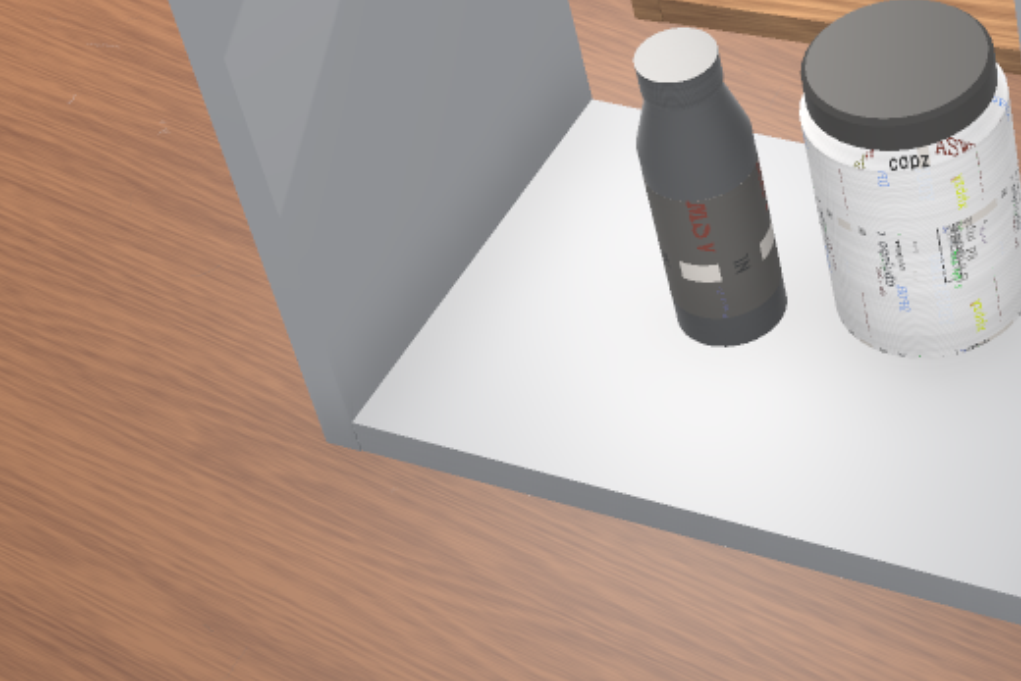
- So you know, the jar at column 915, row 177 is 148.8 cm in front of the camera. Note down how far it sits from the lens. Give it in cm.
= 148.8
